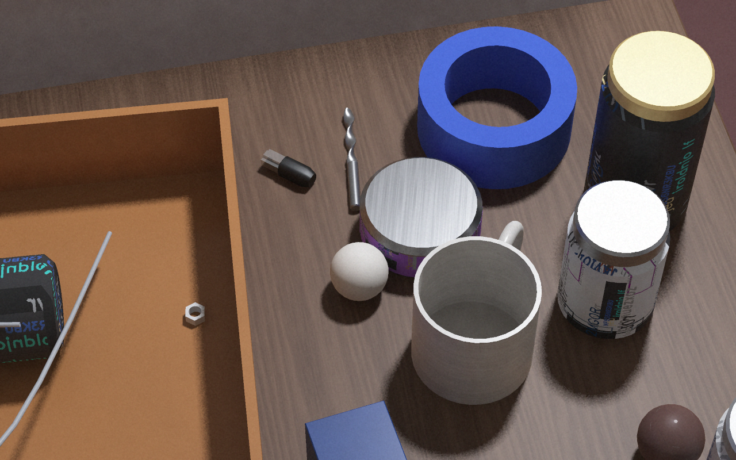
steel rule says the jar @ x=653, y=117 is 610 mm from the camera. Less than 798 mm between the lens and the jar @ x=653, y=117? Yes
